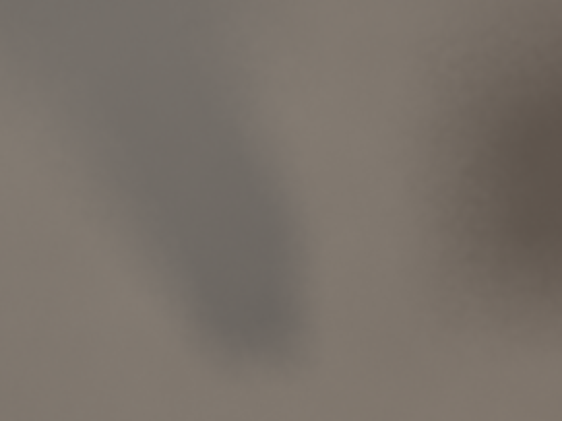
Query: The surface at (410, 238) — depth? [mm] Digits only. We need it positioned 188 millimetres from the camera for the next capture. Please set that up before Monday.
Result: 164
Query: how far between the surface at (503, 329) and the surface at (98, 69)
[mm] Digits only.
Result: 76
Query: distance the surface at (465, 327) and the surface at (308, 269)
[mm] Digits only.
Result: 27
